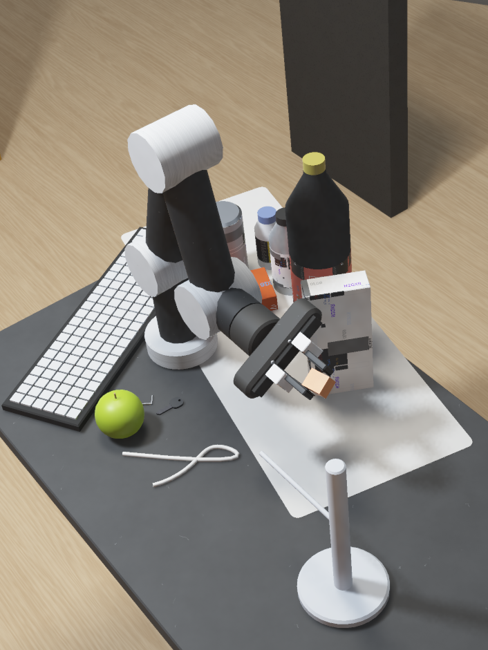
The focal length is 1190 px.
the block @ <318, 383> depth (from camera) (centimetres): 146
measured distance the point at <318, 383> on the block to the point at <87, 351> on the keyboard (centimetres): 46
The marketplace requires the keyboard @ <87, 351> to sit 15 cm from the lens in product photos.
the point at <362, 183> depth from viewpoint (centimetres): 317
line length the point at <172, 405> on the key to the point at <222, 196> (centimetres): 165
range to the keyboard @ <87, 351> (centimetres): 178
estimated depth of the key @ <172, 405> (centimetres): 170
